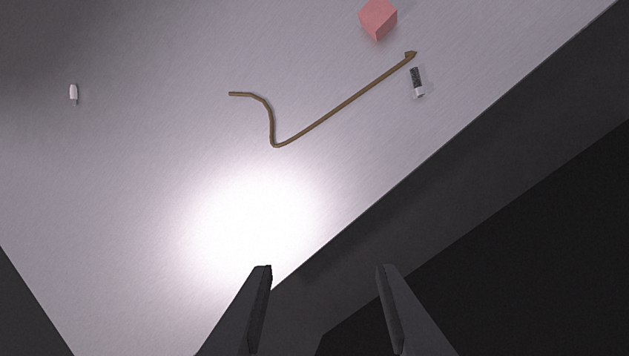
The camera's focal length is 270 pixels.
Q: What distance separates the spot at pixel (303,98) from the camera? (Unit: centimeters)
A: 35.6 cm
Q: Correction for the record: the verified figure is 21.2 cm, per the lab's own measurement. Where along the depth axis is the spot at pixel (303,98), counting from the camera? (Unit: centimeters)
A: 21.2 cm
